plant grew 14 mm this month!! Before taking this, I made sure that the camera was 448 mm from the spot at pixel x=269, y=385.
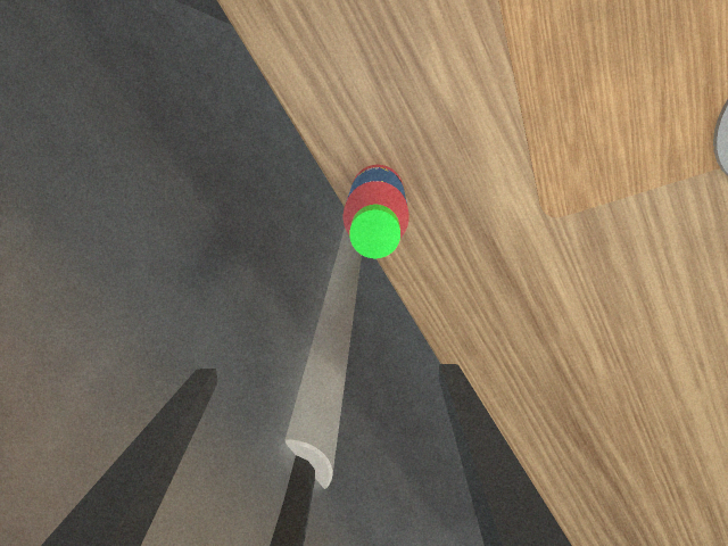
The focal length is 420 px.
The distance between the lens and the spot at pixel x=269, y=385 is 448 mm.
